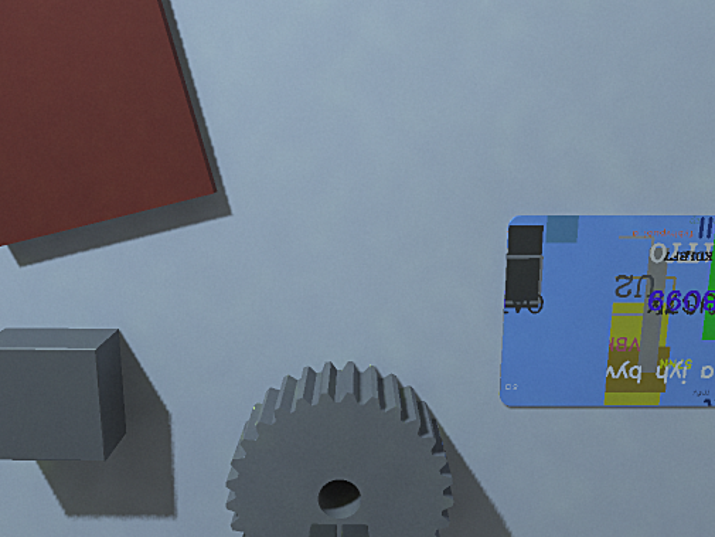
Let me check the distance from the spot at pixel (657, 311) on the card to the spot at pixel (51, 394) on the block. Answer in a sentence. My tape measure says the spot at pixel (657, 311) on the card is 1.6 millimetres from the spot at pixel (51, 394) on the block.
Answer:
Roughly 162 millimetres. The 1.6 millimetres figure must have the wrong number or unit.
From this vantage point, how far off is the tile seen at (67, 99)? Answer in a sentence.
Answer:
It's roughly 171 millimetres from the lens.
